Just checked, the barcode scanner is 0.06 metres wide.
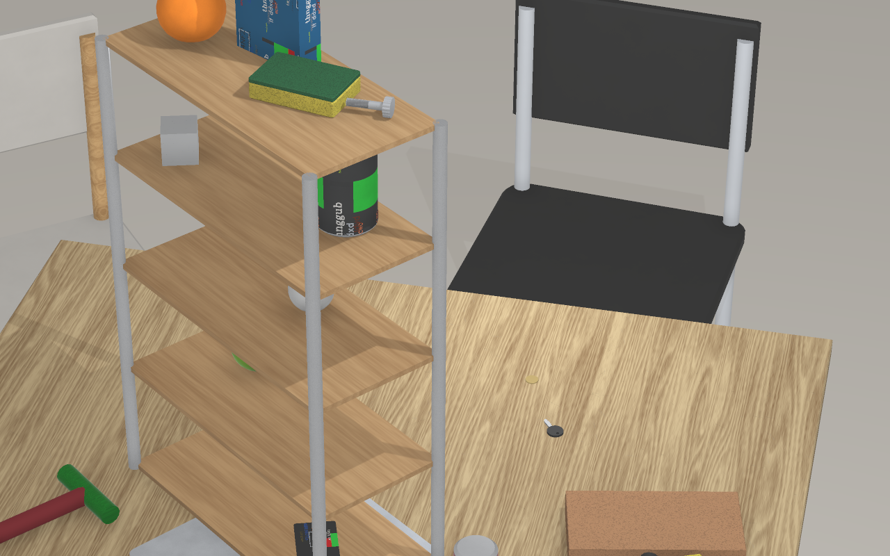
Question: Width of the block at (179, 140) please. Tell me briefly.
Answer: Looks like 0.04 metres.

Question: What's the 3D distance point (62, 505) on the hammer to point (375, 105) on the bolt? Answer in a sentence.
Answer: My estimate is 0.76 metres.

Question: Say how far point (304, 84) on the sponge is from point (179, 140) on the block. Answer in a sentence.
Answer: They're about 0.25 metres apart.

